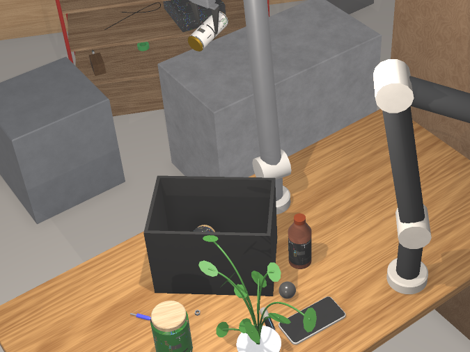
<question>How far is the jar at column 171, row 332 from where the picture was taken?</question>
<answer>It's about 1.88 m away.</answer>
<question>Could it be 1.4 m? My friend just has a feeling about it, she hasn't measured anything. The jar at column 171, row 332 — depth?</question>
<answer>Somewhere near 1.88 m.</answer>
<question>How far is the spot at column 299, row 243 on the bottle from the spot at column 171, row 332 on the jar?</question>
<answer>I get 0.41 m.</answer>
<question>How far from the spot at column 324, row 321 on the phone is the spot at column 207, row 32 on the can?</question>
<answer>Looks like 0.87 m.</answer>
